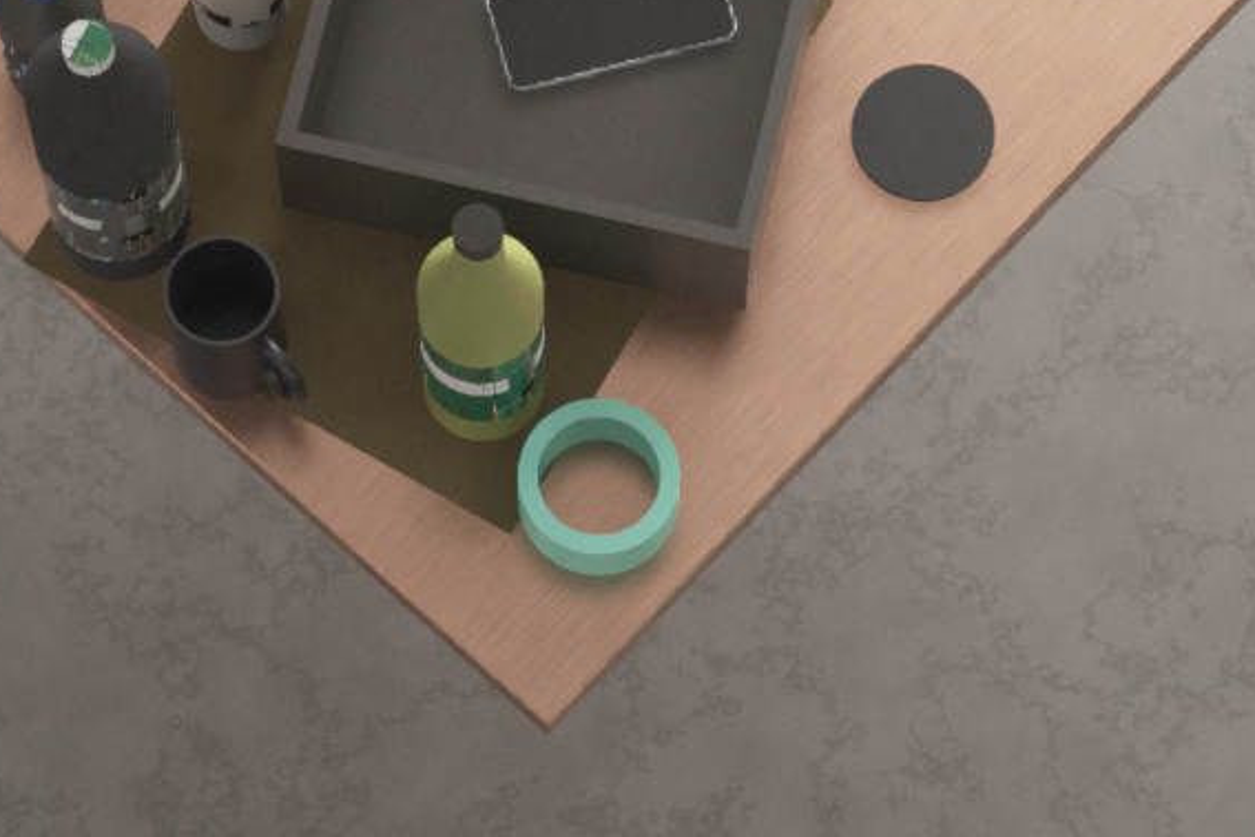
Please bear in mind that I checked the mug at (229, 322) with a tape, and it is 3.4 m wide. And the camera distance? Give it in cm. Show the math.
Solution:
3.4 m can't be right, so I'll go by the picture.
True span ≈ 7.2 cm
Opposite edges: (170, 341), (282, 313)
Span in the image = √((282 - 170)² + (341 - 313)²) = 115 px
Focal length ≈ 6320 px
Depth = focal length × true span / span in the image = 6320 × 7.2 / 115 = 395.7 cm
